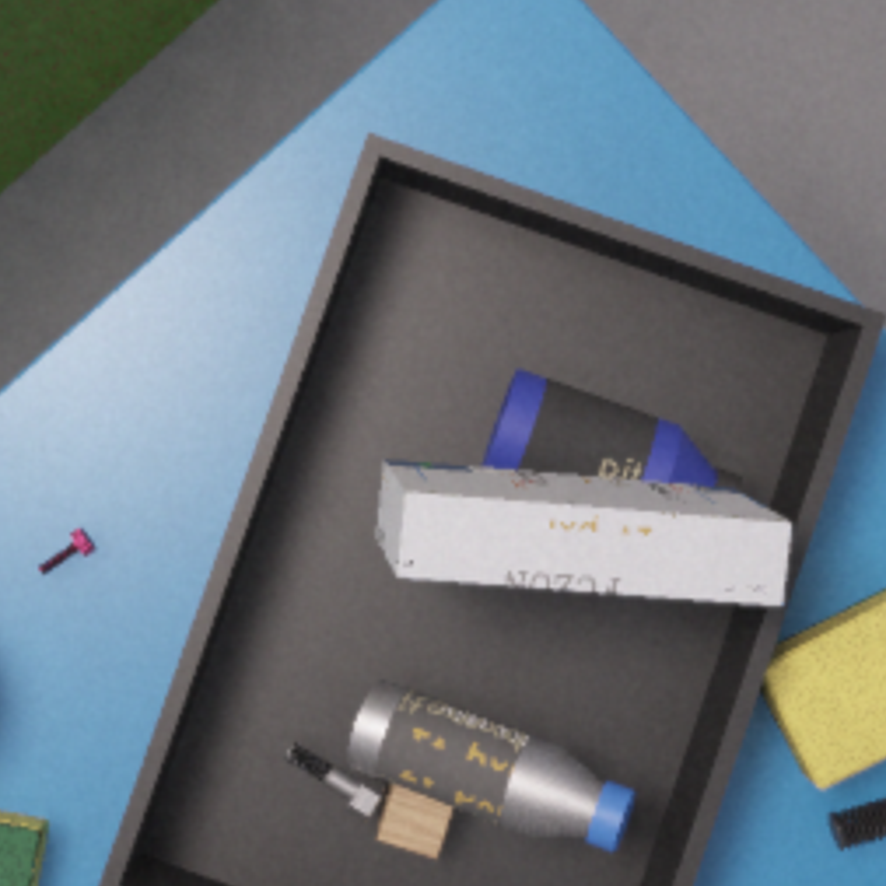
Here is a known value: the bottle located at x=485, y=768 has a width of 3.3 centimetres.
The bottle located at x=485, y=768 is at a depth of 66.9 centimetres.
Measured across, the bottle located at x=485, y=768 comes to 3.3 centimetres.
